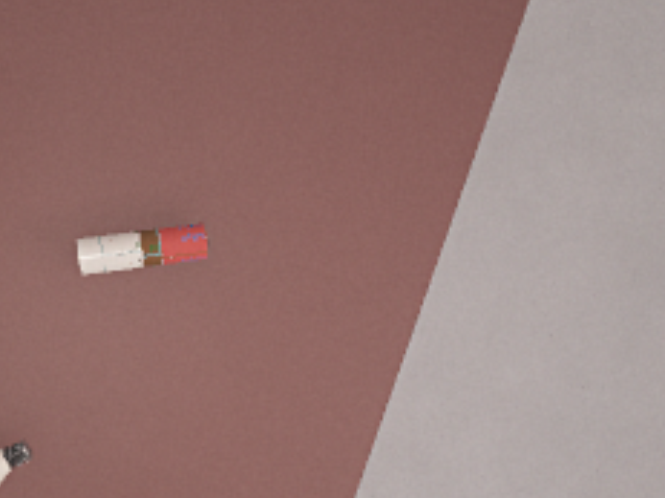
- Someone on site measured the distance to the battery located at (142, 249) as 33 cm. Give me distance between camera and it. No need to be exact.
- 33 cm
